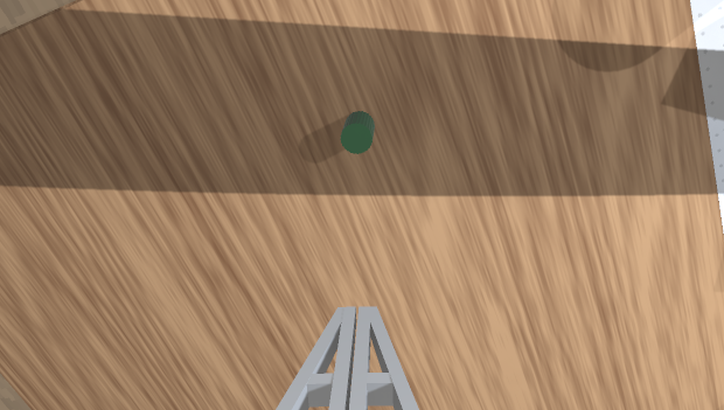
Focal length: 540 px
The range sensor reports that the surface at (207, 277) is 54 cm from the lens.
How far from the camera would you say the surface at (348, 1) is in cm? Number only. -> 42.2
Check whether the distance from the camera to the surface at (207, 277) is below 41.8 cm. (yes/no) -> No.
